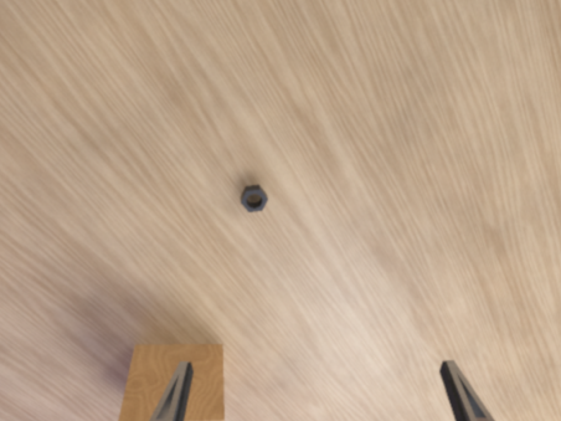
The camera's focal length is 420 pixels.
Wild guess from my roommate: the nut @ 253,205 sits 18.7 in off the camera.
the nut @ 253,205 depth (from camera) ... 9 in
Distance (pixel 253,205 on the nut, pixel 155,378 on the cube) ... 4.7 in
